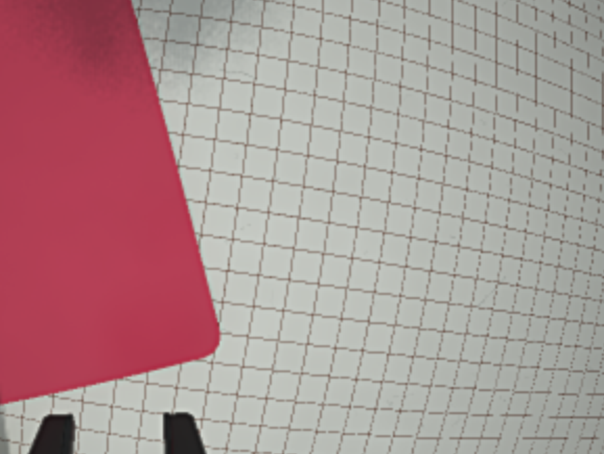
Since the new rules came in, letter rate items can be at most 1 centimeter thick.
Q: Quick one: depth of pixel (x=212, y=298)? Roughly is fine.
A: I'd say 20 centimeters.
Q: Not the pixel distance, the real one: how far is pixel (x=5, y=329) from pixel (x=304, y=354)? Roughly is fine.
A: Approximately 12 centimeters.
